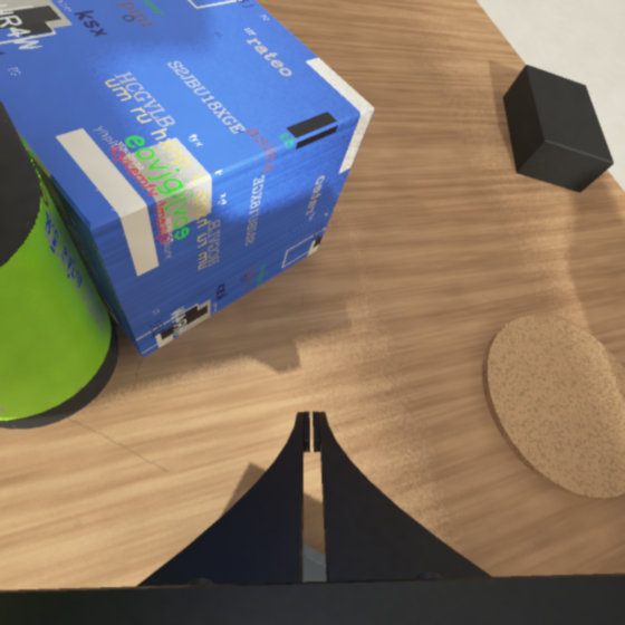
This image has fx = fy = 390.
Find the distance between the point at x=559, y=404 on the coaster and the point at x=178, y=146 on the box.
19.1 centimetres
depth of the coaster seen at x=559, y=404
18.1 centimetres
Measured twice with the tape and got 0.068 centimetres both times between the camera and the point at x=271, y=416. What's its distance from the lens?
That 0.068 centimetres doesn't fit this picture. I'd estimate 15.2 centimetres.
